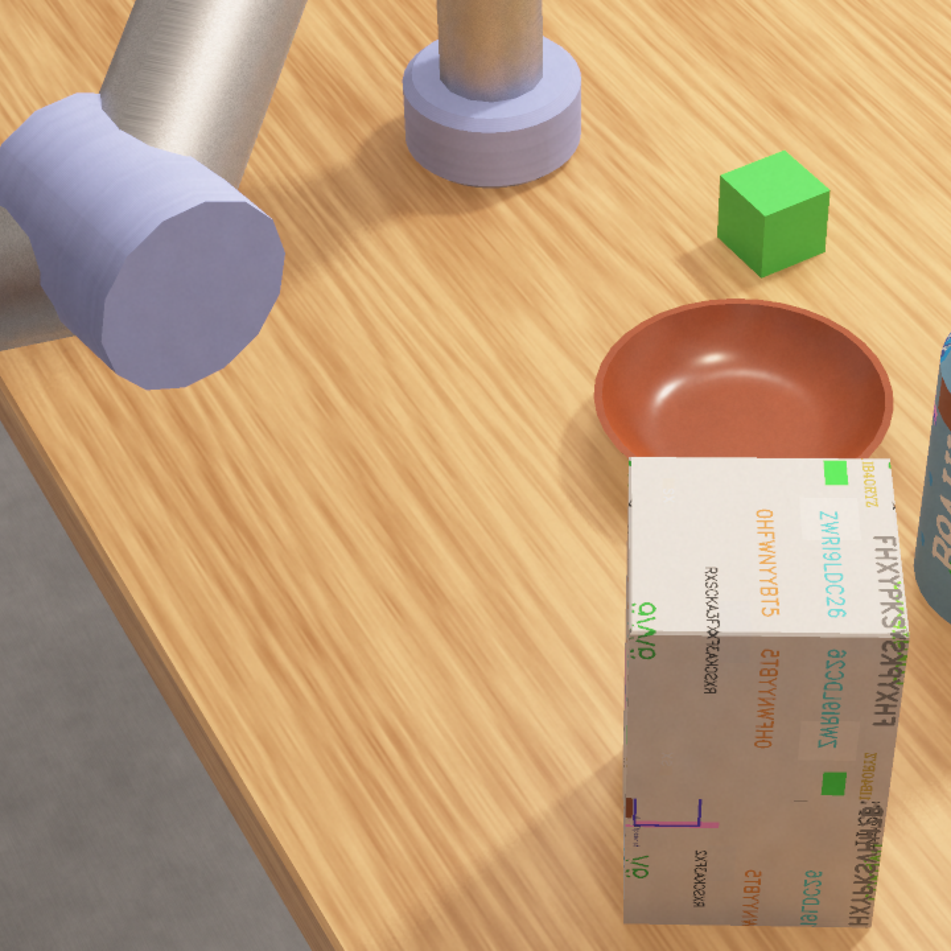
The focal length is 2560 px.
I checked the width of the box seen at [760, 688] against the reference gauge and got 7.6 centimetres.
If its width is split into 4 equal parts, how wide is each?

It works out to 1.9 centimetres.

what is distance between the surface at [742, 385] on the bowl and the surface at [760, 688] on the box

26.6 centimetres

